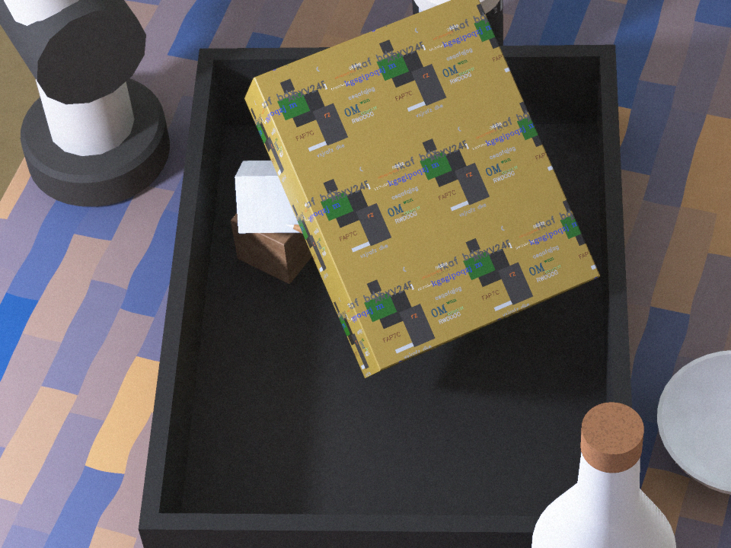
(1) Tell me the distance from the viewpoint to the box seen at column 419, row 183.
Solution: 1.27 m
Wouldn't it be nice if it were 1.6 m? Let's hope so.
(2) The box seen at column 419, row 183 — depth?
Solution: 1.27 m
